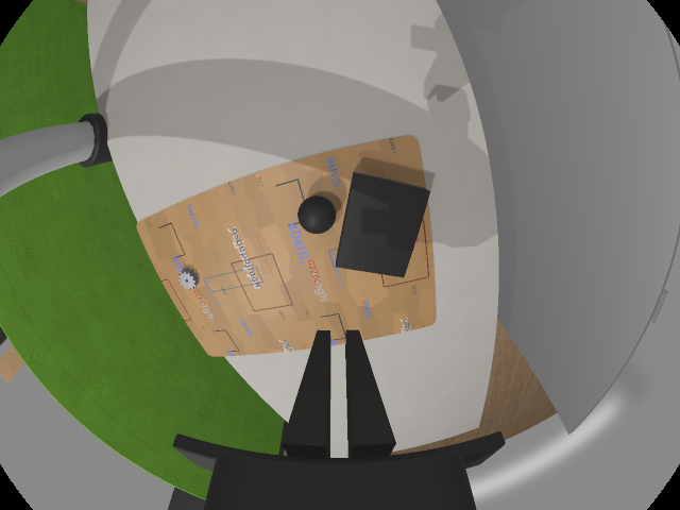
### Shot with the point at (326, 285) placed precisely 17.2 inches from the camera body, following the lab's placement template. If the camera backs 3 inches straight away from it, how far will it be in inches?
20.2 inches.

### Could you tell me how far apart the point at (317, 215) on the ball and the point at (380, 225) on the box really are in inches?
3.7 inches.

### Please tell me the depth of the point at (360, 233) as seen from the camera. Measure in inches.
14.2 inches.

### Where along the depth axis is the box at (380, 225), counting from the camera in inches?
14 inches.

